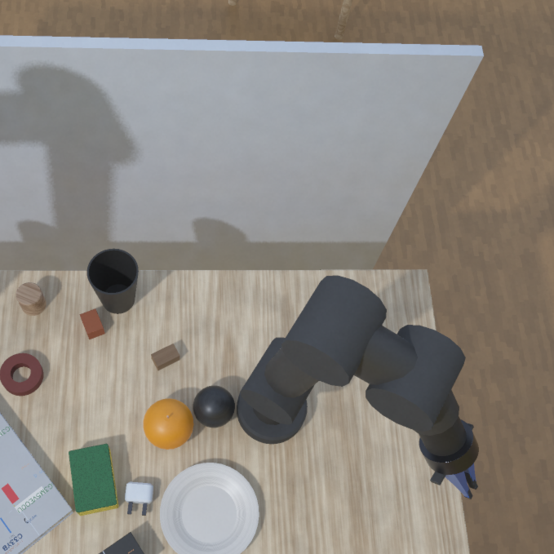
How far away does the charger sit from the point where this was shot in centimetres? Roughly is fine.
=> Looks like 113 centimeters.
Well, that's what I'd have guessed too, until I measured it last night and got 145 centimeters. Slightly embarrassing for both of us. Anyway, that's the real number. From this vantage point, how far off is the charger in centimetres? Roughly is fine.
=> 145 centimeters, going by the figure you gave.
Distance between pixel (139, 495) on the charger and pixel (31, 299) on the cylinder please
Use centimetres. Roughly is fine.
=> It comes to 47 centimeters.
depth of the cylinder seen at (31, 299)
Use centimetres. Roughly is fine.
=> 157 centimeters.
